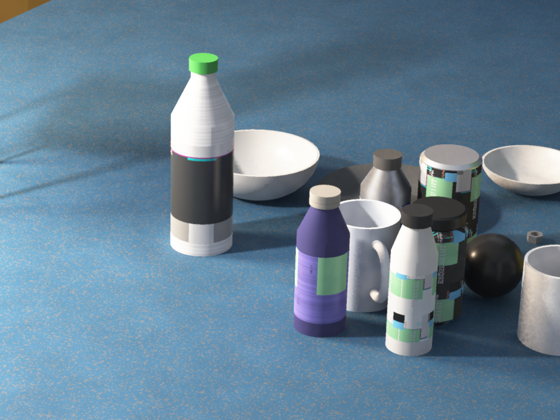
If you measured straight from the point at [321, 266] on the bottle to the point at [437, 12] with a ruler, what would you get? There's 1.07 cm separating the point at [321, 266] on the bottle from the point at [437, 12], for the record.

1.07 cm can't be right. It looks like about 1.07 m.

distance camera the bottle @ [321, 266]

Roughly 1.73 m

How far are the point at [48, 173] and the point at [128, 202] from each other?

Roughly 0.13 m

